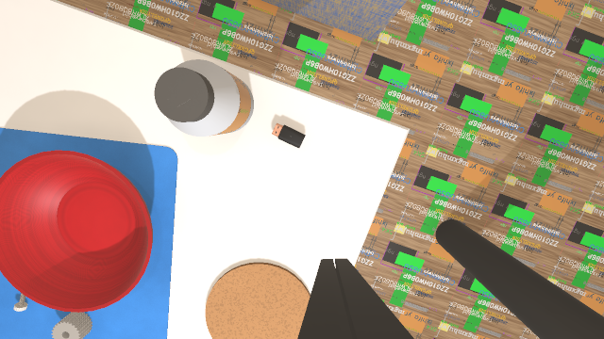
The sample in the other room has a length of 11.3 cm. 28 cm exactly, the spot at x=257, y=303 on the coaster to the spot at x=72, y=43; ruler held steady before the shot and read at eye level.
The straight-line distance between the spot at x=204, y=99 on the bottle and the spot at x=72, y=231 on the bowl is 21.4 cm.
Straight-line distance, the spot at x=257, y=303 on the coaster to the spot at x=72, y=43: 28 cm.
